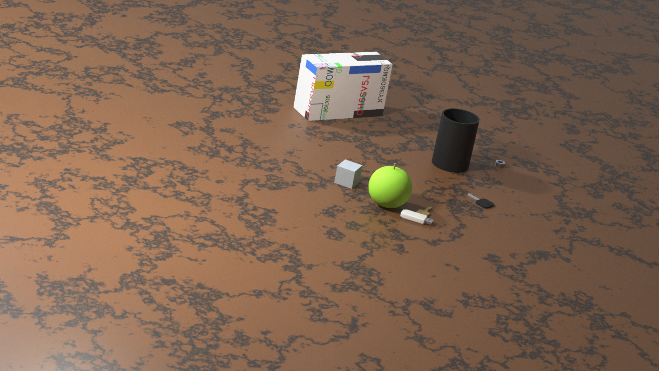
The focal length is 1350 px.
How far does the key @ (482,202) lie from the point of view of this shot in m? 2.25 m
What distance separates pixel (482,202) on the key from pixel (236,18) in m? 0.87 m
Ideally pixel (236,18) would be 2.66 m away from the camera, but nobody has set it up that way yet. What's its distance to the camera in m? 2.88 m
